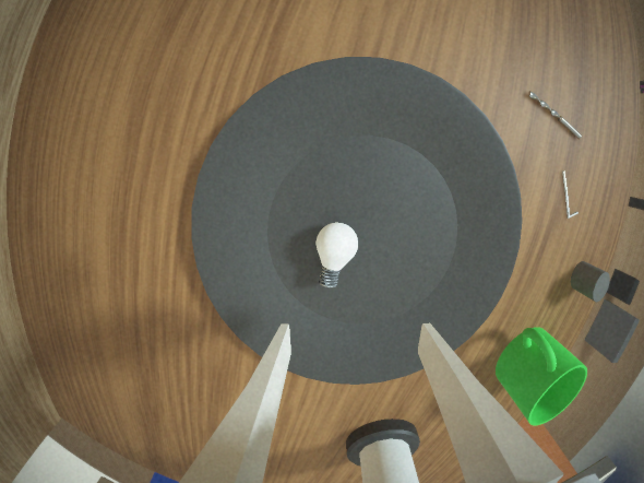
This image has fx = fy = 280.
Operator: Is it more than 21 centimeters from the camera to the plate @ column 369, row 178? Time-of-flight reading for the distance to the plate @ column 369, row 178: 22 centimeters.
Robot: yes
